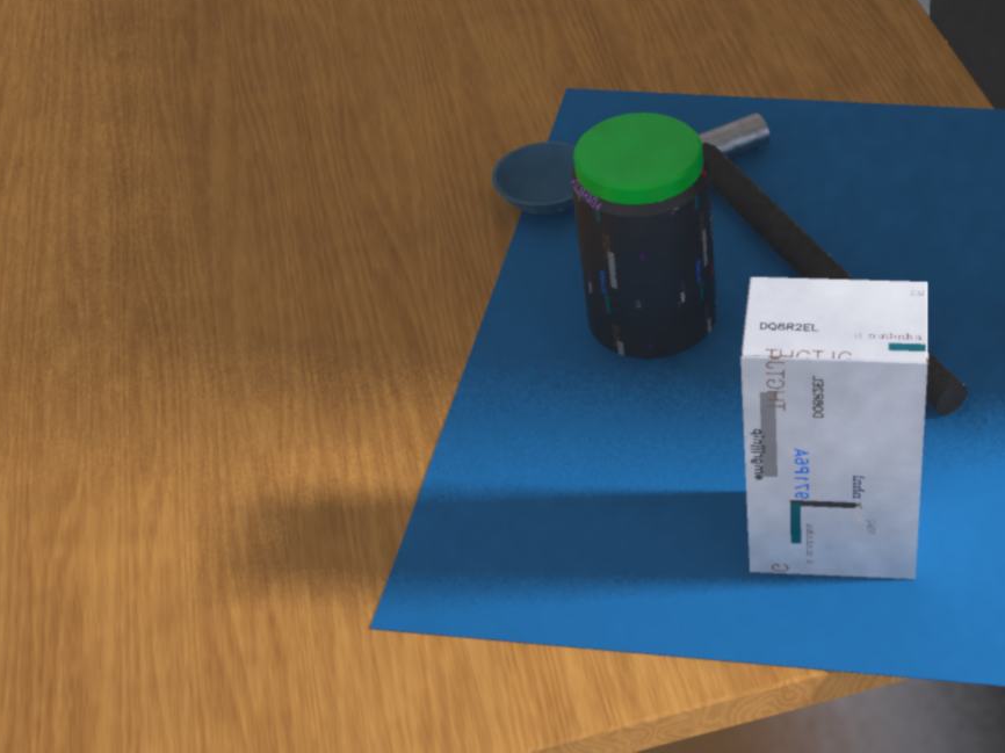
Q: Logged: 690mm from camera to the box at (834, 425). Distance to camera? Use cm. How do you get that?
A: Distance from the camera ~ 69.0 cm (your figure)
Answer: 69.0 cm
